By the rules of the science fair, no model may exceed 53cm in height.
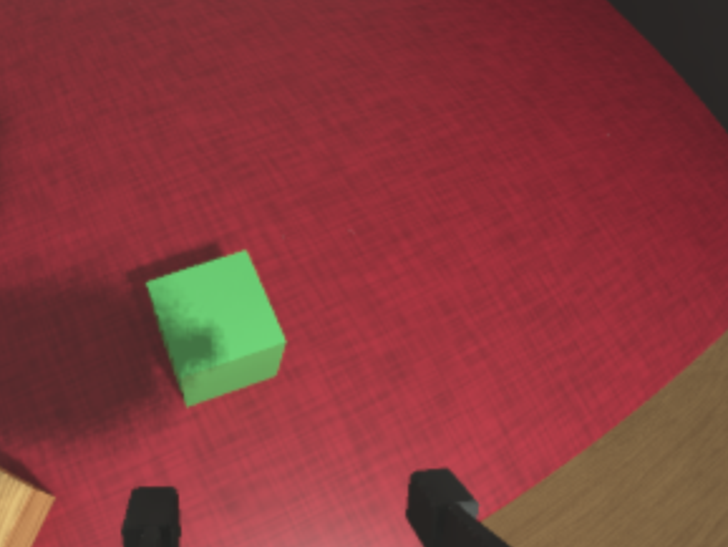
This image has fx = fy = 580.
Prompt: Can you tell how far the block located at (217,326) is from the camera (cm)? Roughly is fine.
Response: 26cm

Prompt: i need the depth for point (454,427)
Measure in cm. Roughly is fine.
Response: 32cm

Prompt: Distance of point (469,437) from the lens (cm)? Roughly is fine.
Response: 32cm

